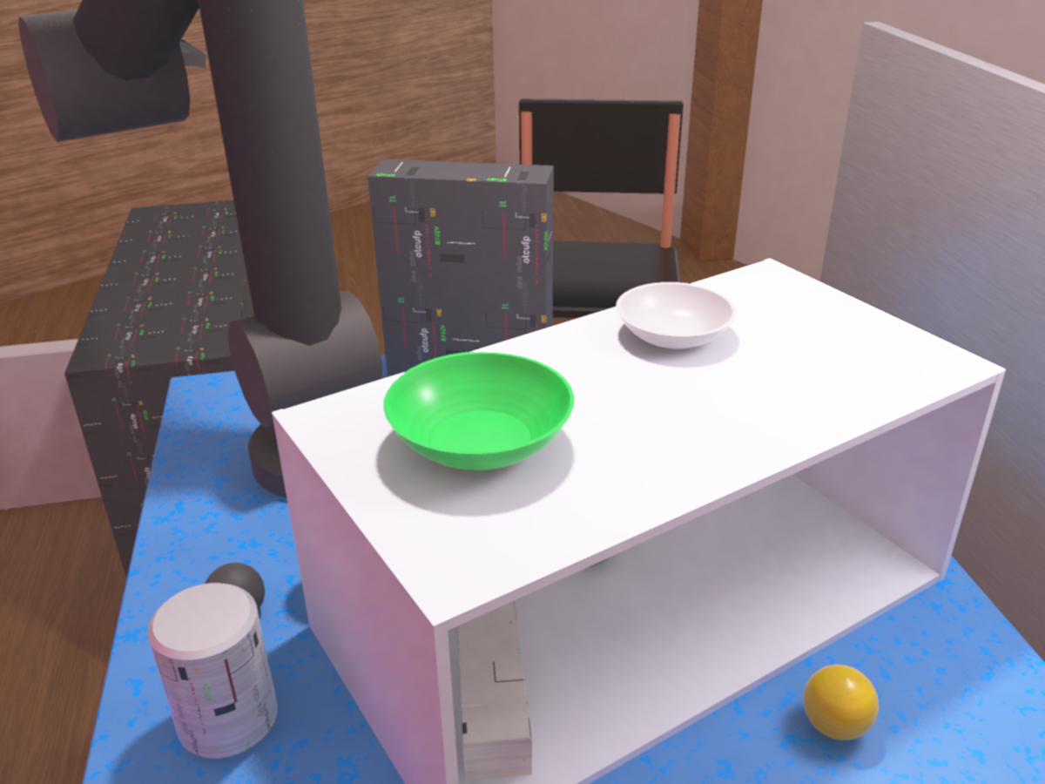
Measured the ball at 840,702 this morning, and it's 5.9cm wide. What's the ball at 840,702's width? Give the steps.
True span = 5.9 cm (your figure)
So the width is 5.9 cm.
